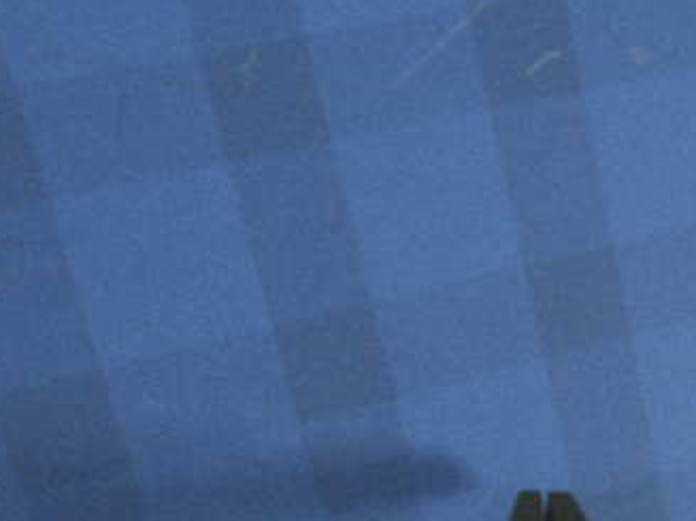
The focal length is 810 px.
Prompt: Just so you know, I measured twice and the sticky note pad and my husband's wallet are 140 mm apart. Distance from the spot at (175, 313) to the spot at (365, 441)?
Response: approx. 28 mm

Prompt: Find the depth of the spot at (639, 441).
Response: approx. 103 mm

